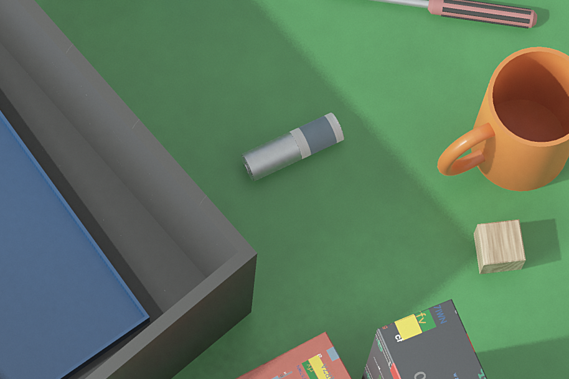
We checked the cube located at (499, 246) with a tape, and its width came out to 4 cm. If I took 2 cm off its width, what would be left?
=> 2 cm.
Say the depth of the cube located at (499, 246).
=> Approx. 234 cm.
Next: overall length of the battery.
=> Approx. 9 cm.
